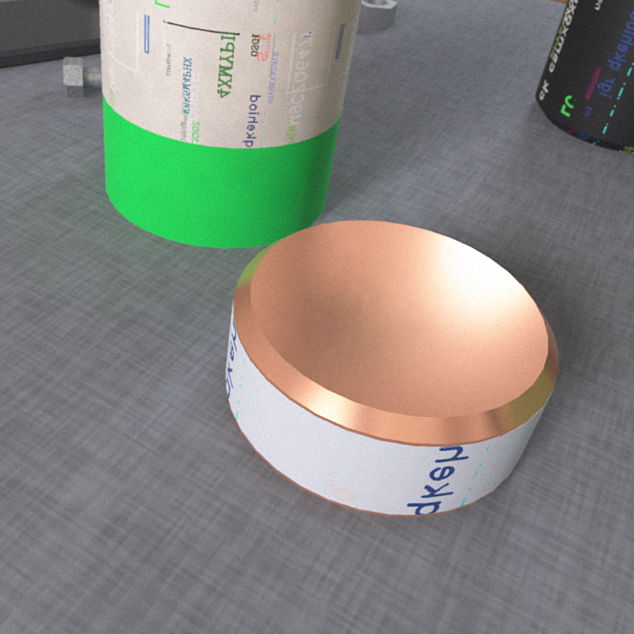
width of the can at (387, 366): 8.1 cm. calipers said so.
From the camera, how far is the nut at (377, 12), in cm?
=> 46.1
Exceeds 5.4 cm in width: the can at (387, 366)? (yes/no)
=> yes
